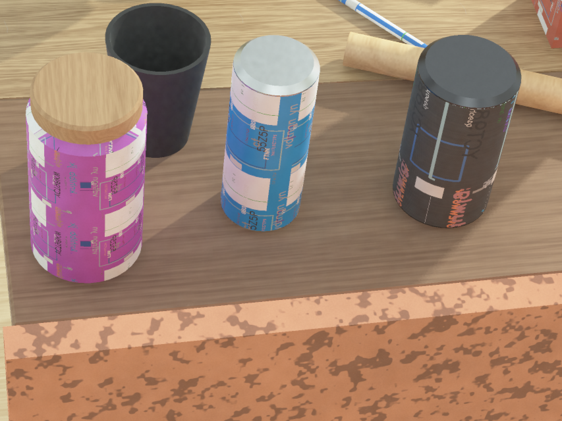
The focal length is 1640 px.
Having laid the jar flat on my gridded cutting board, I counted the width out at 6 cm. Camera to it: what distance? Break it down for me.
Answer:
True span ≈ 6.0 cm (from the question)
Endpoints: (28, 167), (144, 167)
Span in the image = 144 − 28 = 116 px
Depth = focal length × true span / span in the image = 1640 × 6.0 / 116 = 84.8 cm
